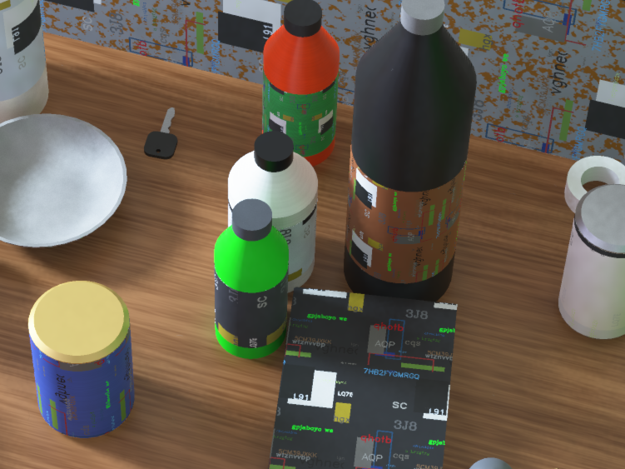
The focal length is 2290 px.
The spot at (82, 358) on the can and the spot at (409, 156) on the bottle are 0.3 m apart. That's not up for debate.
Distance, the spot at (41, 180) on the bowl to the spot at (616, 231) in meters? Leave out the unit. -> 0.5
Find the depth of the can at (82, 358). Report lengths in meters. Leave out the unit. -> 1.8
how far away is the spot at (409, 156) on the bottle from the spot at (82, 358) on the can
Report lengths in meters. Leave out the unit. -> 0.3
